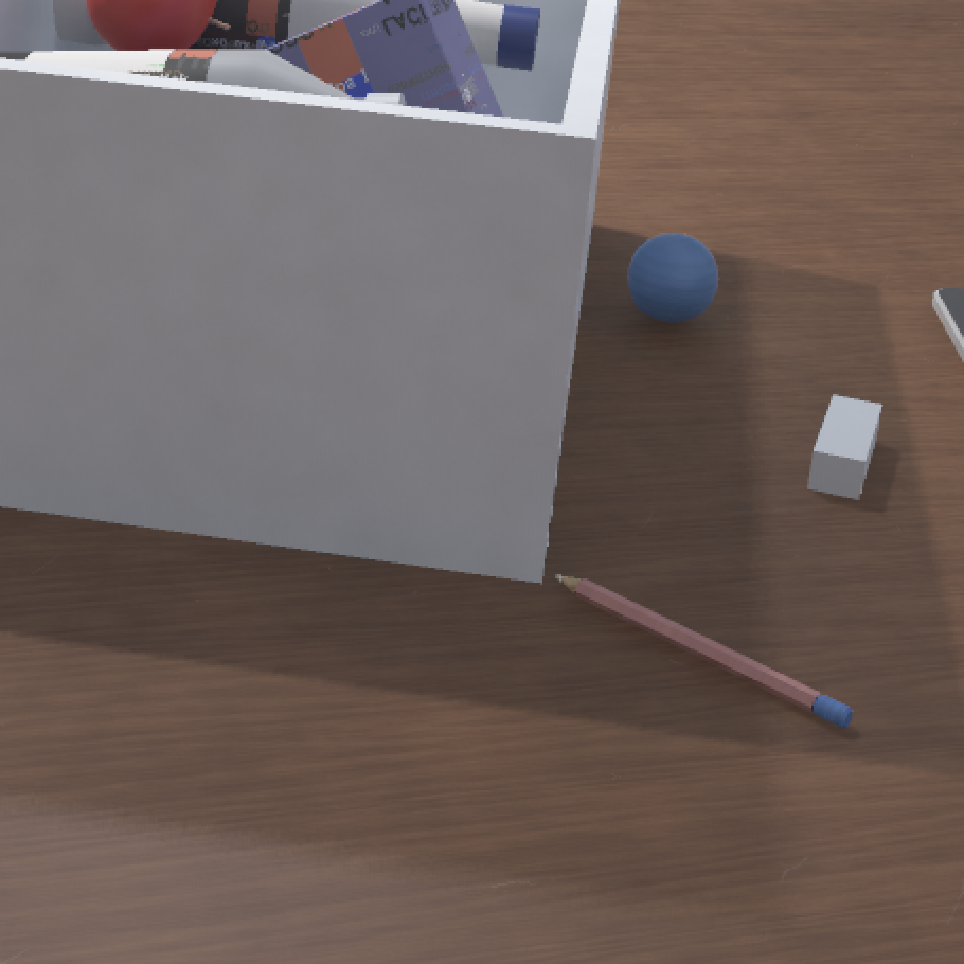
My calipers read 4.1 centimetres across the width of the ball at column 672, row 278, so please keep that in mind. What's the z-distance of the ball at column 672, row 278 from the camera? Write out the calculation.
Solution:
True size = 4.1 cm (as stated)
Endpoints: (628, 277), (717, 277)
Size in pixels = 717 - 628 = 89 px
Focal length ≈ 2200 px
Distance = focal length × true size / size in pixels = 2200 × 4.1 / 89 = 101.3 cm
